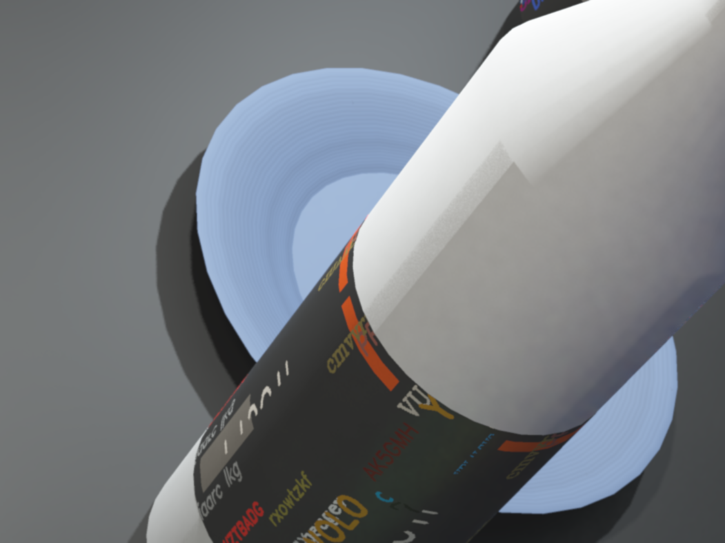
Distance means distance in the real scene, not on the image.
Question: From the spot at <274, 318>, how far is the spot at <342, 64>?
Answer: 167 mm

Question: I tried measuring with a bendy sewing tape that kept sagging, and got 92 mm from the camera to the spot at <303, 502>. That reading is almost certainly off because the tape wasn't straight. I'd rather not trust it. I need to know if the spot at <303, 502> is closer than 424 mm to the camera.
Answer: No

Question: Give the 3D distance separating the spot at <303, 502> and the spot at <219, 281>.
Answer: 156 mm

